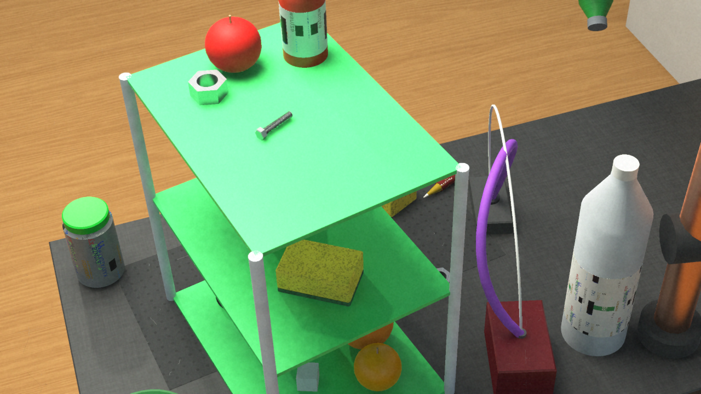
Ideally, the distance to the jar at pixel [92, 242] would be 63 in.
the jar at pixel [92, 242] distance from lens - 60 in.
